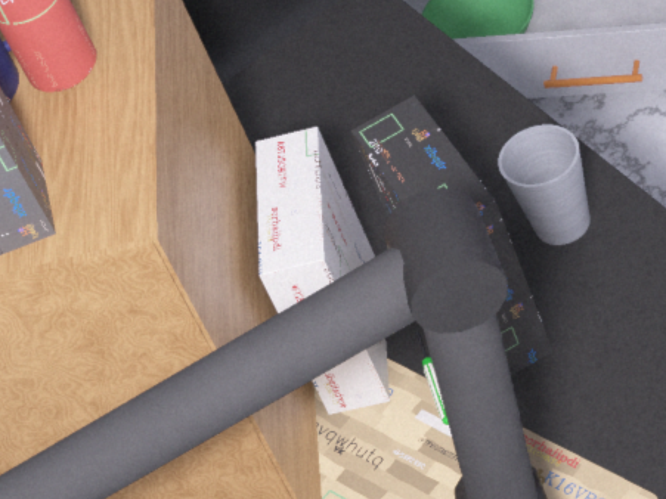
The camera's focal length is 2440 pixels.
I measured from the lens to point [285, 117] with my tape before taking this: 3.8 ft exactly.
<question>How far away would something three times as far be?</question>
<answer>11.4 ft.</answer>
